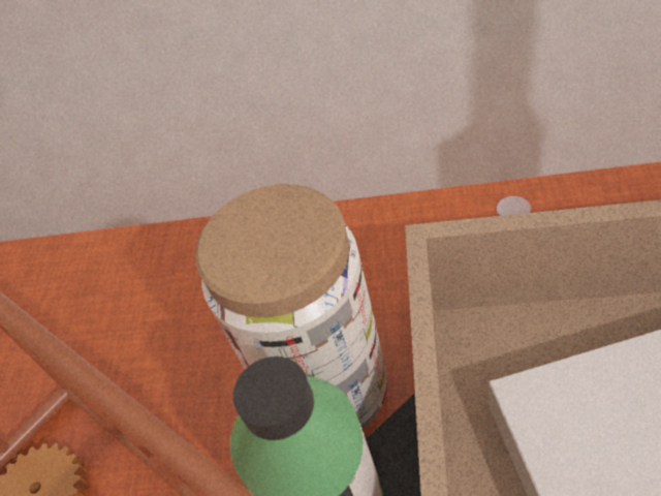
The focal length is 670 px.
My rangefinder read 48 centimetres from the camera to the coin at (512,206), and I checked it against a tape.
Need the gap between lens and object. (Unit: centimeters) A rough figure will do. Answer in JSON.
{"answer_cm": 48}
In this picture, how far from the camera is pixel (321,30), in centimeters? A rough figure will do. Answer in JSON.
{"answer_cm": 70}
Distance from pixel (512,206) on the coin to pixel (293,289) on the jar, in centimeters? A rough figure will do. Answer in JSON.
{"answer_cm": 25}
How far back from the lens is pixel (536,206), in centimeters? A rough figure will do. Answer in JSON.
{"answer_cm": 48}
